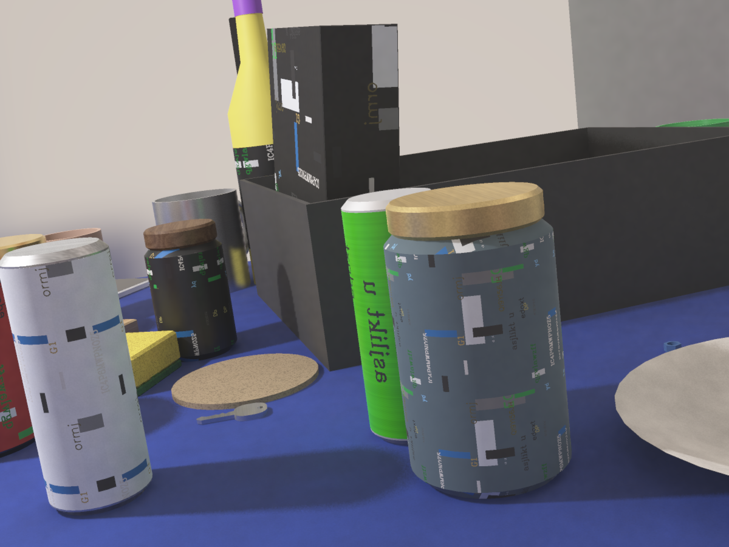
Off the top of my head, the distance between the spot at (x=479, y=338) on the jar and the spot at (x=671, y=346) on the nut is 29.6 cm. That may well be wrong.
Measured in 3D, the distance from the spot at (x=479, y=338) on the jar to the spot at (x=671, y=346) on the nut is 23.6 cm.
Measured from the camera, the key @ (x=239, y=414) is 53.9 cm away.
